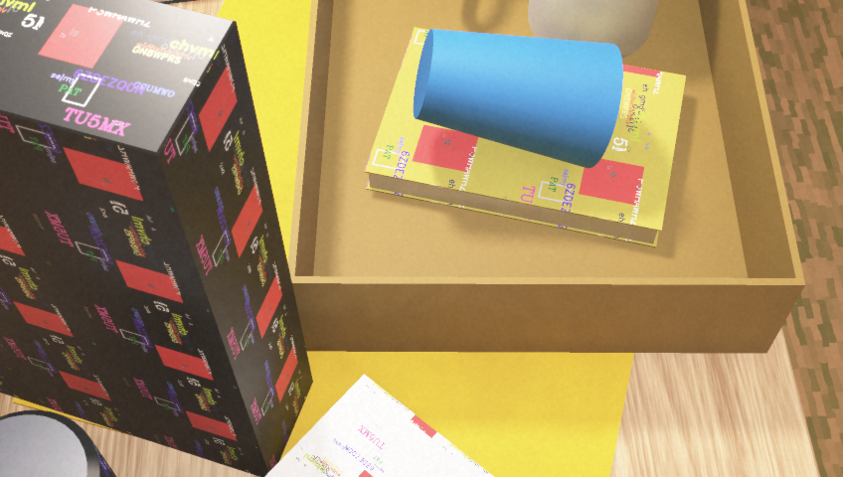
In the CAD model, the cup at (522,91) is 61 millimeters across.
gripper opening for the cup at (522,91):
61 millimeters
